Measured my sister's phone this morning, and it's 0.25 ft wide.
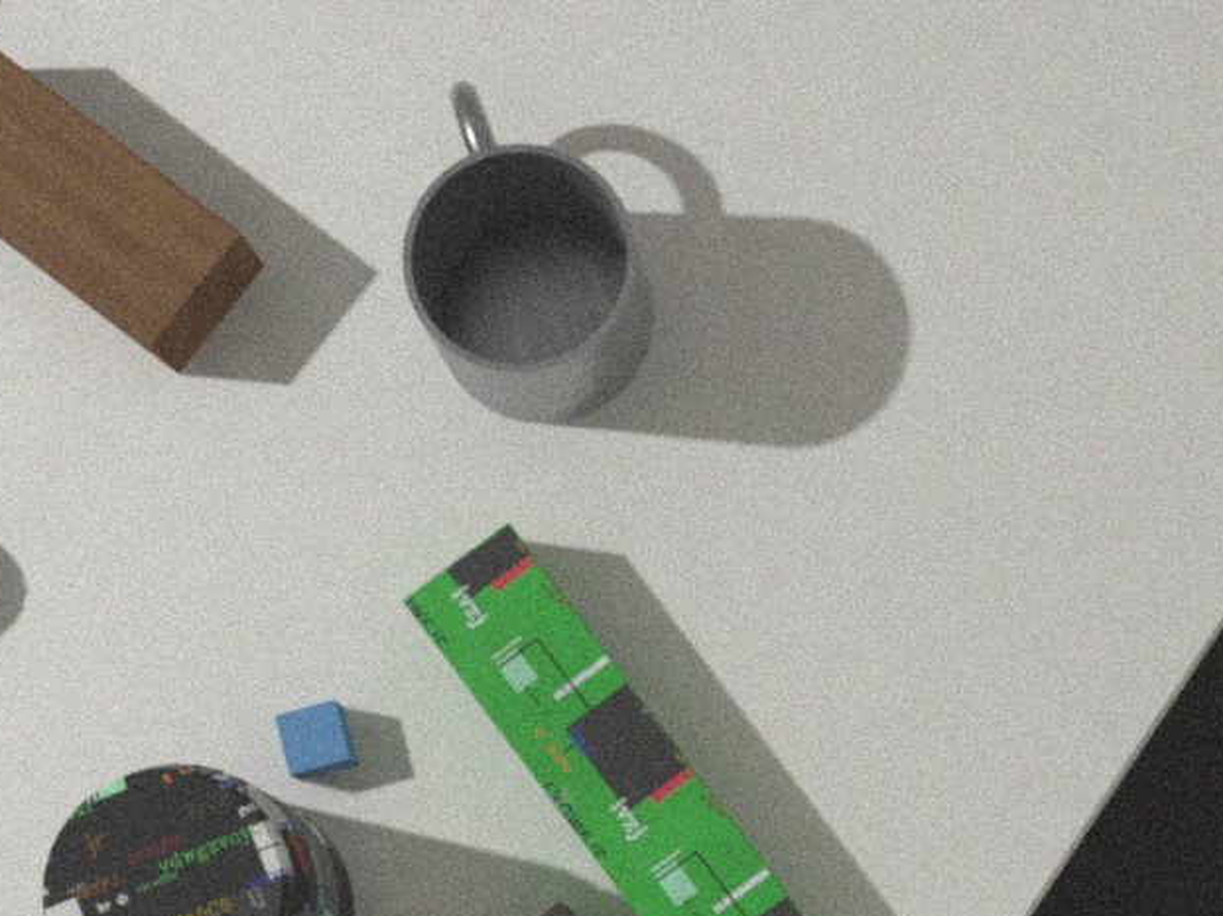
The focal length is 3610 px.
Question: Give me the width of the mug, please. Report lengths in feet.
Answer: 0.3

